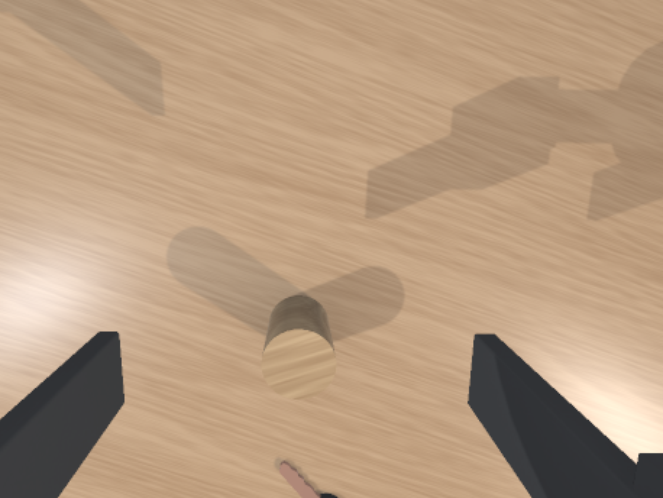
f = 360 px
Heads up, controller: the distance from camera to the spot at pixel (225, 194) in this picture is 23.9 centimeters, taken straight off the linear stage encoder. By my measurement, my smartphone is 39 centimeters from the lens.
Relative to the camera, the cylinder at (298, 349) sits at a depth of 21 centimeters.
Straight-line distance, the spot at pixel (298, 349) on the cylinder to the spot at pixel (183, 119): 16.3 centimeters.
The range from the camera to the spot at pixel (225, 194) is 23.9 centimeters.
